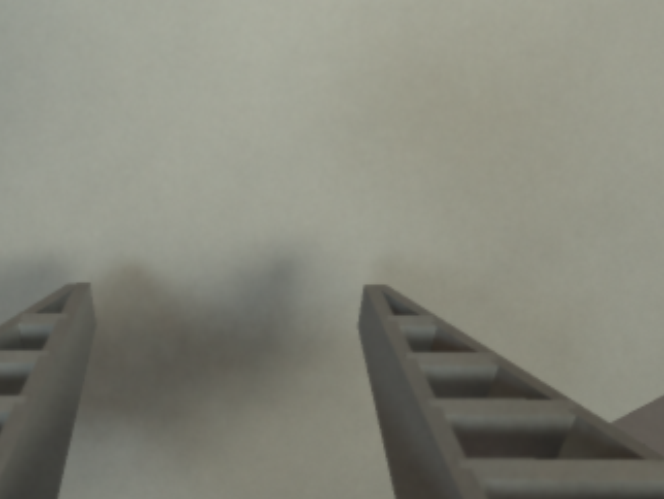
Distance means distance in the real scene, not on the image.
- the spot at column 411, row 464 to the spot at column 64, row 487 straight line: 115 mm.
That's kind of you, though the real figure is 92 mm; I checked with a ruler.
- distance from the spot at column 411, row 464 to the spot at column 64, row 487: 92 mm.
